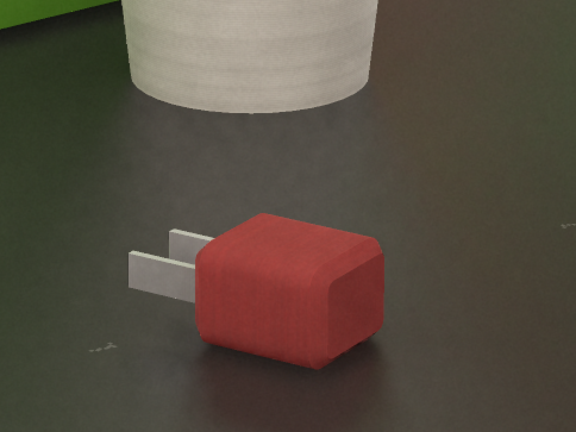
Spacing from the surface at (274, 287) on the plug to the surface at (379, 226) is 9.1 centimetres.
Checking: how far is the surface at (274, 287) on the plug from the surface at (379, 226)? Using the given value, 9.1 centimetres.
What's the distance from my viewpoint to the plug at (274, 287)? 89.1 centimetres from the camera.
